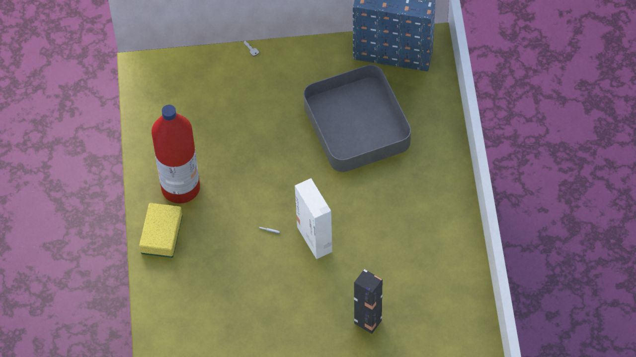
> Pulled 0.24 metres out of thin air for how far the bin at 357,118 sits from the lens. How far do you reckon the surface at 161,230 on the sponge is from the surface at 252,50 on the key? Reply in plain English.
From the surface at 161,230 on the sponge to the surface at 252,50 on the key it is 0.54 metres.
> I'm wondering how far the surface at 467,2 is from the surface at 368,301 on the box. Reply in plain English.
The segment joining the surface at 368,301 on the box and the surface at 467,2 has a length of 1.76 metres.
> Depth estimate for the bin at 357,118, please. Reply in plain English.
The depth of the bin at 357,118 is 4.38 metres.
